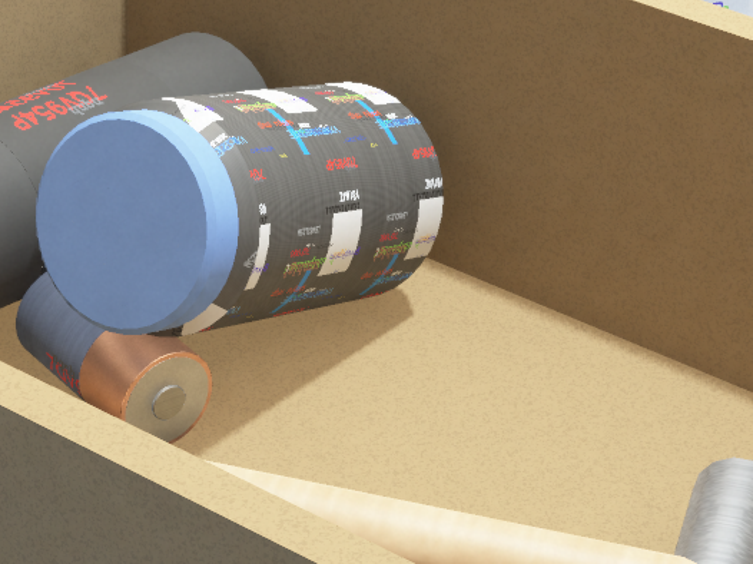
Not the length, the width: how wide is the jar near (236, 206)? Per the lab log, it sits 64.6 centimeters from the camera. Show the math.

Depth = 64.6 cm (given)
Opposite edges: (216, 93), (262, 318)
Size in pixels = √((262 − 216)² + (318 − 93)²) = 230 px
Focal length ≈ 2820 px
True size = depth × size in pixels ÷ focal length = 64.6 × 230 ÷ 2820 = 5.3 cm
